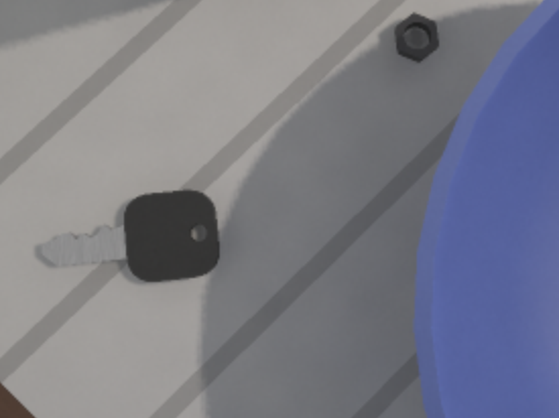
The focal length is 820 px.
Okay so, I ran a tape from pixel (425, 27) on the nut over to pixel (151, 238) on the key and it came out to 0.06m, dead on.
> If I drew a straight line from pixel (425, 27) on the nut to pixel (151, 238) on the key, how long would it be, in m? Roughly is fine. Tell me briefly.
I get 0.06m.
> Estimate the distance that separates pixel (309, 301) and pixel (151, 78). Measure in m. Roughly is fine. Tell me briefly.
0.05m
